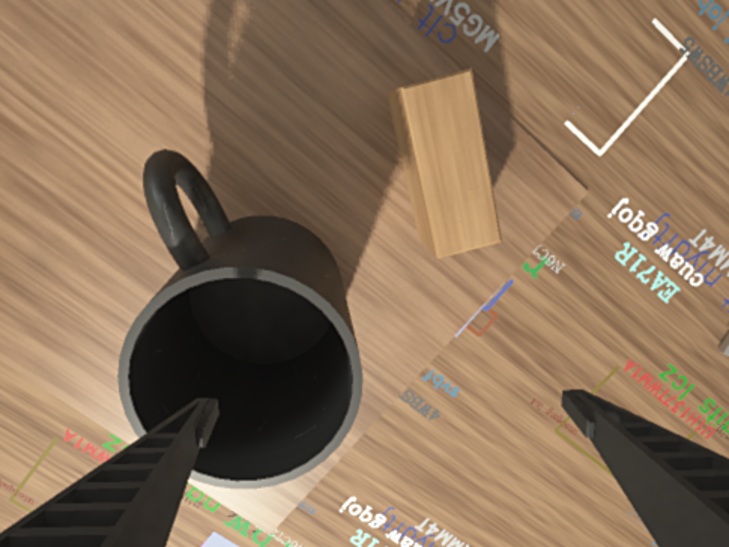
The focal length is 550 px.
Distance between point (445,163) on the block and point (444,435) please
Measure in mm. 146
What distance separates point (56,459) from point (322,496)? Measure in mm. 136
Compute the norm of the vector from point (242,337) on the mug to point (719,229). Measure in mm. 229
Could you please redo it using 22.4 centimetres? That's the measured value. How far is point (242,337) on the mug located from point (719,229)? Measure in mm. 224
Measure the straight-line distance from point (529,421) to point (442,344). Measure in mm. 64
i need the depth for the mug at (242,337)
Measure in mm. 249
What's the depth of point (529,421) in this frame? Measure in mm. 281
